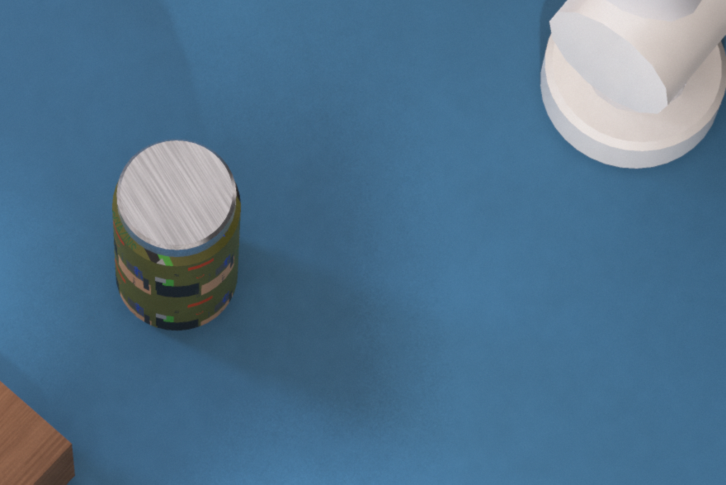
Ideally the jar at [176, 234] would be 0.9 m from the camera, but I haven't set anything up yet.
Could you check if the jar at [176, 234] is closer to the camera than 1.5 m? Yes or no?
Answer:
No.
